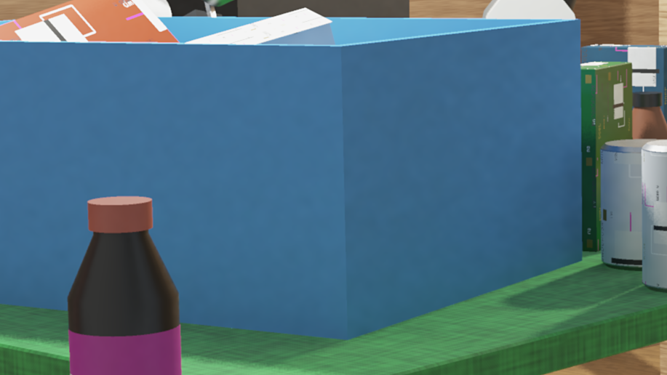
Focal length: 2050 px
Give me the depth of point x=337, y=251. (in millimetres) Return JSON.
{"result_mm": 1530}
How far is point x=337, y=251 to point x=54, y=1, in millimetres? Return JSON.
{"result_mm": 3294}
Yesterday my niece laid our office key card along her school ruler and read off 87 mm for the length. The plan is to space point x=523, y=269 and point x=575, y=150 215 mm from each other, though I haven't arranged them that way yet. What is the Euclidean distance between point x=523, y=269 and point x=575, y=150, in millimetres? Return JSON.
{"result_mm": 140}
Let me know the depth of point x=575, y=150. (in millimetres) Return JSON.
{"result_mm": 1845}
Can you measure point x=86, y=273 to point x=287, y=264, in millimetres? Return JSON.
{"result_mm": 610}
